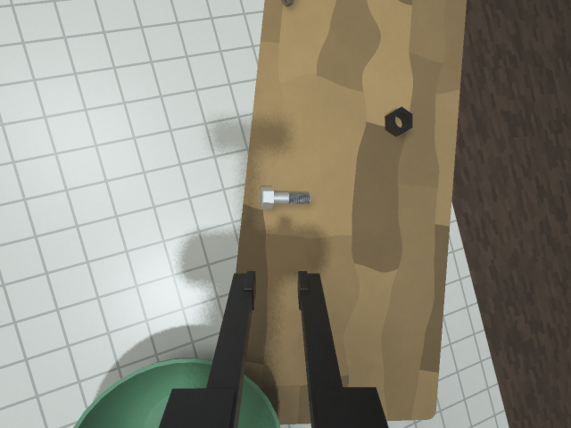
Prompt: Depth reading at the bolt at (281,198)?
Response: Maybe 32.1 cm.

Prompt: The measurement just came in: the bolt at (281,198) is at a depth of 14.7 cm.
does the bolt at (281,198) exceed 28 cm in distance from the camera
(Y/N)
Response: N

